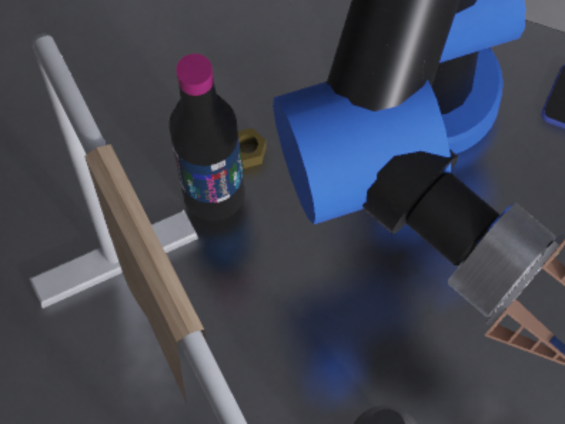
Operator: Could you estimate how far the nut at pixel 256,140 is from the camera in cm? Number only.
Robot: 147.8
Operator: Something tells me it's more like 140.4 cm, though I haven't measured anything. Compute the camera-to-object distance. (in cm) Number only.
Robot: 147.8
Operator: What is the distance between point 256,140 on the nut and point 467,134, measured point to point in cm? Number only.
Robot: 20.5
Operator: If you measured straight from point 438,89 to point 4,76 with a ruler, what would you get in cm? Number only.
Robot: 43.9
